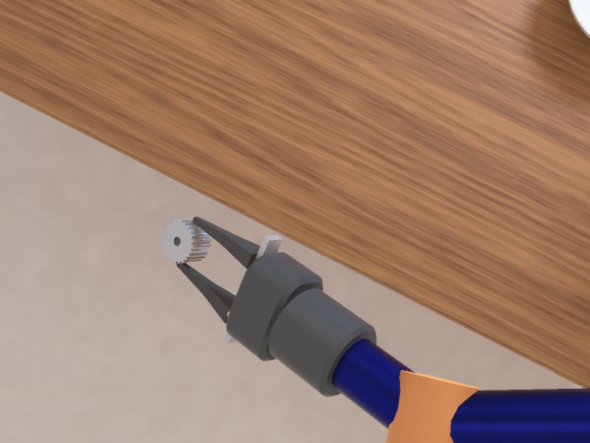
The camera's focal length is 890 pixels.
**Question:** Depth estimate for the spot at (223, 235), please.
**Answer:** 26.7 inches

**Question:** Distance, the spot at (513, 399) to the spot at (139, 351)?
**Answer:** 43.4 inches

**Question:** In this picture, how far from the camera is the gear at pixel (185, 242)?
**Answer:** 27.4 inches

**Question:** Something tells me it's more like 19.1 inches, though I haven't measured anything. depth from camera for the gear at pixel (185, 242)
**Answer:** 27.4 inches

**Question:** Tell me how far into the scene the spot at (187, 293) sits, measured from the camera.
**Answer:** 62.2 inches

